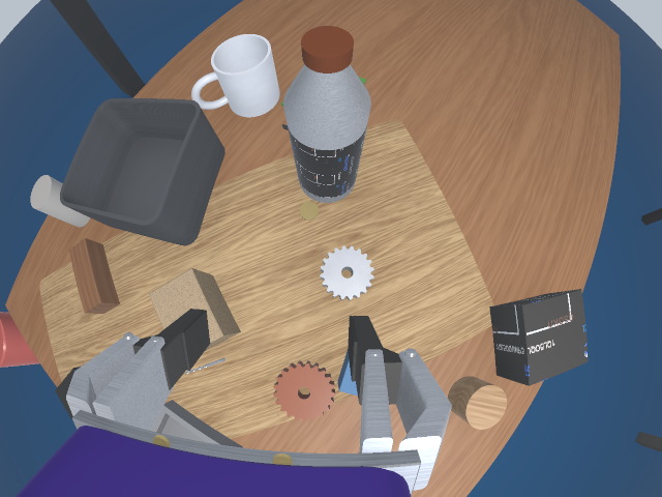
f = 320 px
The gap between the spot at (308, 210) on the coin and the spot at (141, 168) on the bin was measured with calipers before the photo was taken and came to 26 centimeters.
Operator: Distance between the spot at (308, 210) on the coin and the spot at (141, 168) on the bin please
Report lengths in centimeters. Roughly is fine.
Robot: 26 centimeters.
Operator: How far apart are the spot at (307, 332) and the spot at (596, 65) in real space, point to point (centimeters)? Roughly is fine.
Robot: Around 86 centimeters.
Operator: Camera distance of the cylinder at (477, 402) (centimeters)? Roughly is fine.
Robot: Around 29 centimeters.
